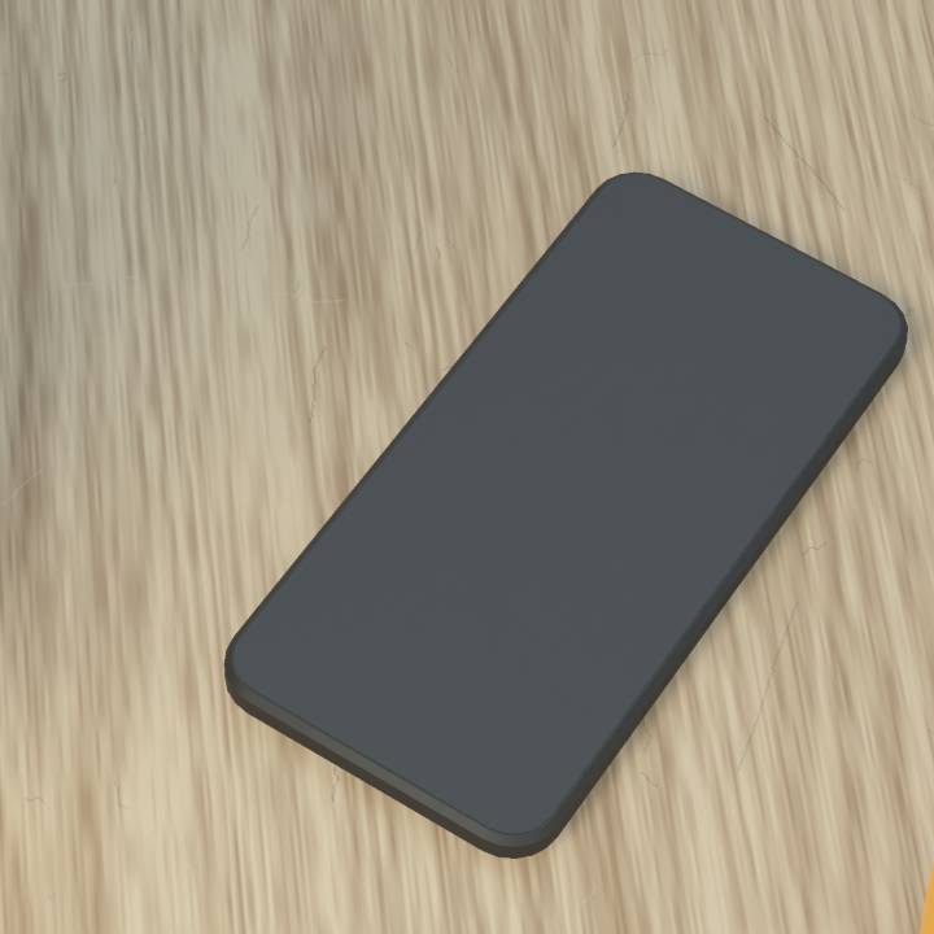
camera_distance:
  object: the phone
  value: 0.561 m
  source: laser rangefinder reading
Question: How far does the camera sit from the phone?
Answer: 0.561 m

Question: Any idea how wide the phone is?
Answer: ~0.056 m

